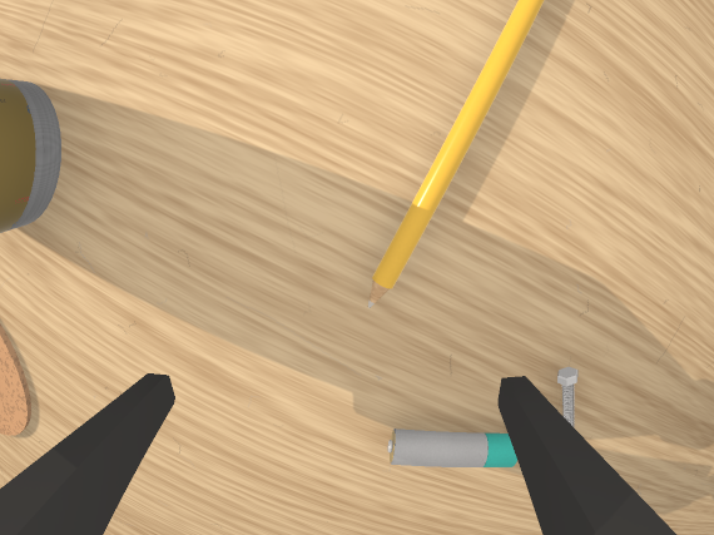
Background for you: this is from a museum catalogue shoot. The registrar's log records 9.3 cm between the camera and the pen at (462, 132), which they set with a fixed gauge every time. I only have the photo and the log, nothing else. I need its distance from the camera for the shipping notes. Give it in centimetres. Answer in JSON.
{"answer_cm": 9.3}
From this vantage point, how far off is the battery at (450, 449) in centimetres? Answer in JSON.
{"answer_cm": 11.5}
